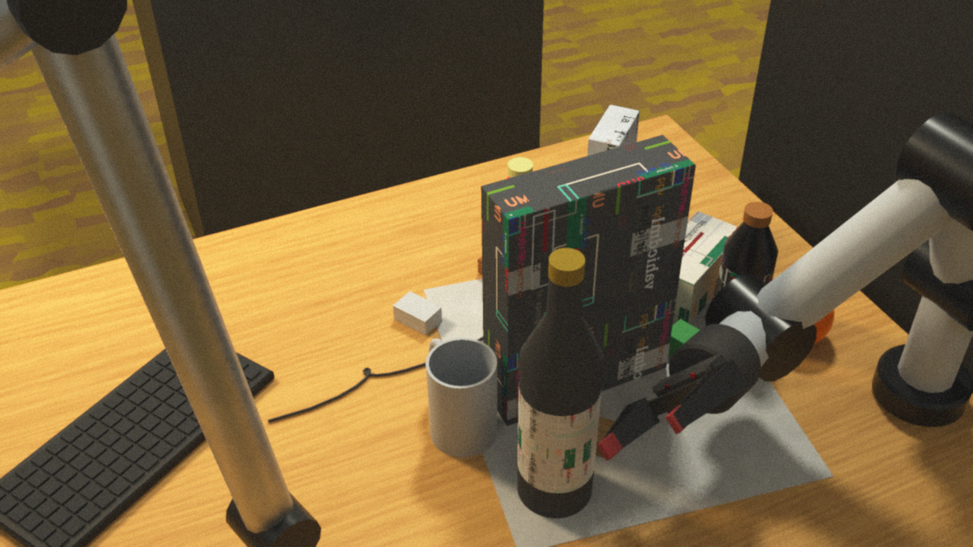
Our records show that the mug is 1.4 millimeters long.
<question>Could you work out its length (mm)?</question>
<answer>I think there's been a mix-up: it looks like 124 millimeters, not 1.4 millimeters.</answer>
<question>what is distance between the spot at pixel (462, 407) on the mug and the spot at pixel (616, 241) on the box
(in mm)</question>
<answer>224 millimeters.</answer>
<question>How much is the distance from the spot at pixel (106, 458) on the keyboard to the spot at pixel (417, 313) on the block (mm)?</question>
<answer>374 millimeters.</answer>
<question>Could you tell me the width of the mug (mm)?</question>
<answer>69 millimeters.</answer>
